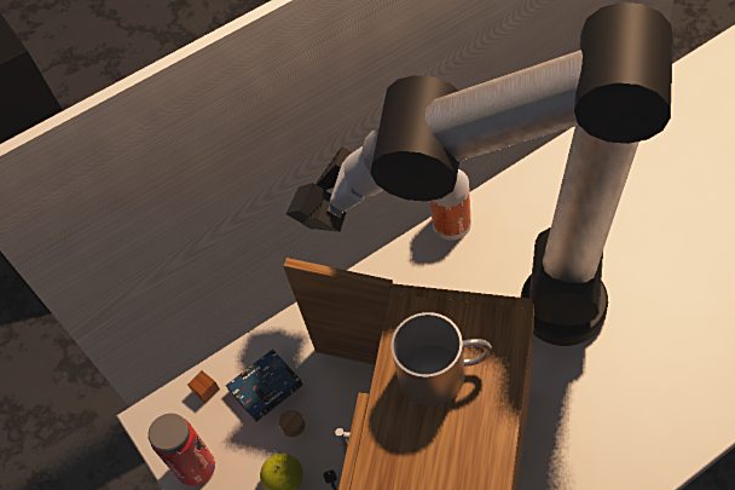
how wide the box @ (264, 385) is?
about 0.09 m
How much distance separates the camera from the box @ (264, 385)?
about 1.64 m
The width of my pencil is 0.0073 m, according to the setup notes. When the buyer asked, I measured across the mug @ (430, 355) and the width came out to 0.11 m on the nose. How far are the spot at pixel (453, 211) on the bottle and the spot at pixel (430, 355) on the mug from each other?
about 0.41 m
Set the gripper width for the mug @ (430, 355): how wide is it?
0.11 m
